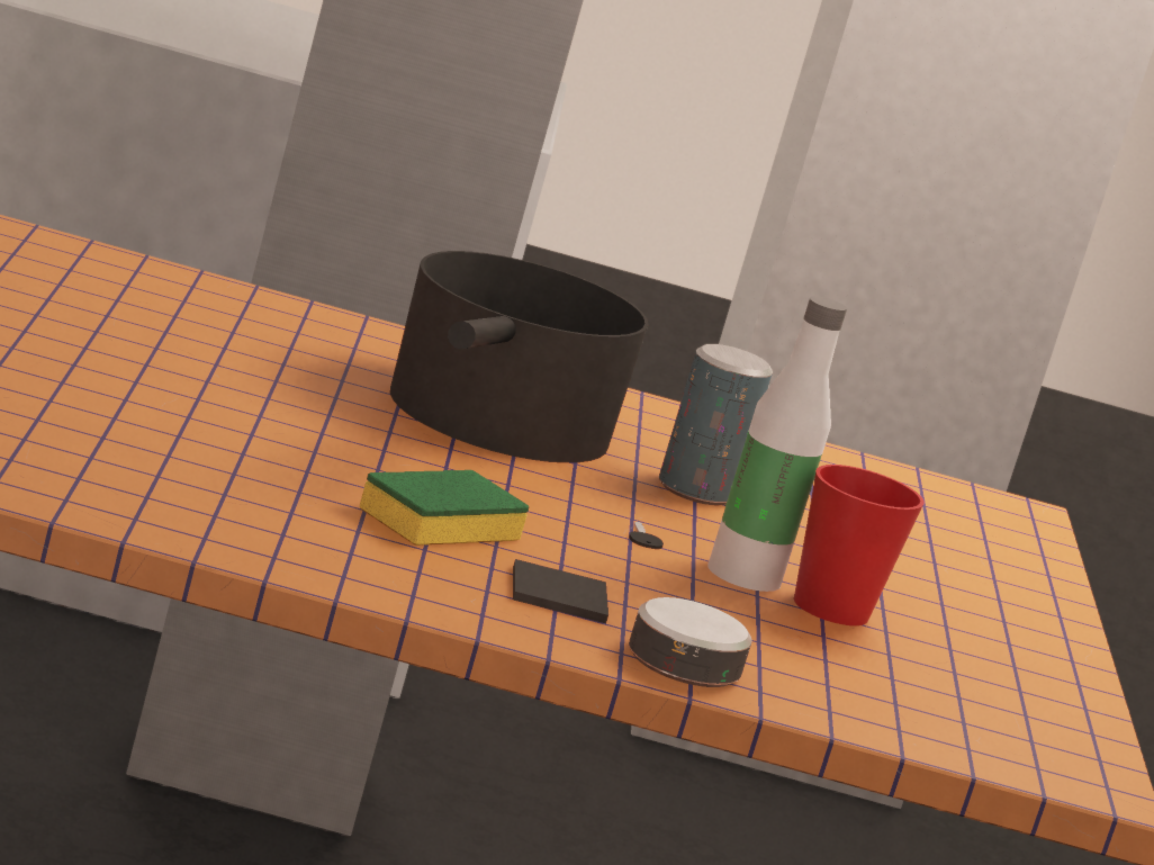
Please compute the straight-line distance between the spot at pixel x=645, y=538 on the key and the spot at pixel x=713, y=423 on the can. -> 0.15 m
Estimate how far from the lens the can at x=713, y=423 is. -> 2.84 m
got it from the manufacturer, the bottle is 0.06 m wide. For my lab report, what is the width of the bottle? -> 0.06 m
